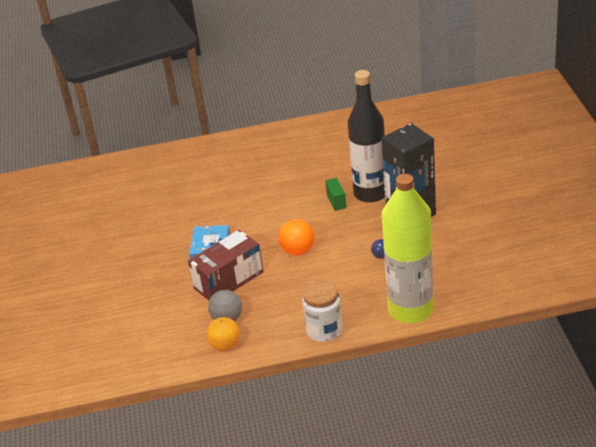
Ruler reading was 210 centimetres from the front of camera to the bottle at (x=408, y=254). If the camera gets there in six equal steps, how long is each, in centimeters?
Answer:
35 cm
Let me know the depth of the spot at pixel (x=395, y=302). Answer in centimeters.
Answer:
roughly 219 cm
